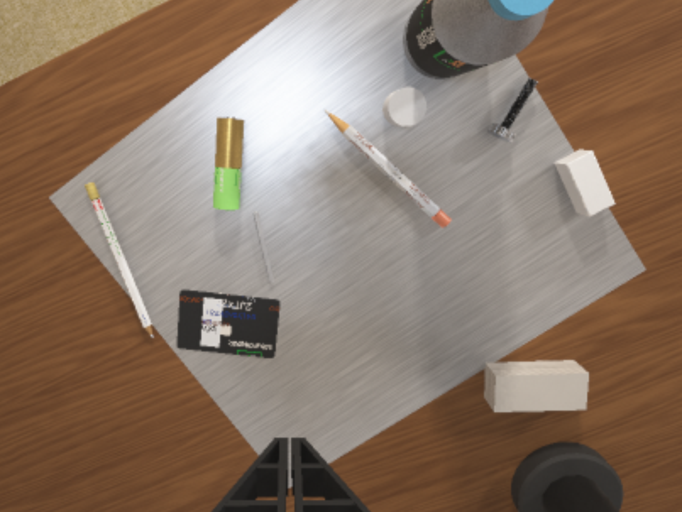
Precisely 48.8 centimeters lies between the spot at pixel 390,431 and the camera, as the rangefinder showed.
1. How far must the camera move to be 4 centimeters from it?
44.8 centimeters
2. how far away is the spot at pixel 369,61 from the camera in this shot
about 41.3 centimeters
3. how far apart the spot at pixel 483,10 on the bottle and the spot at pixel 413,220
about 19 centimeters
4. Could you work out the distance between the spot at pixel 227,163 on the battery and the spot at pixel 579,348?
about 33.4 centimeters
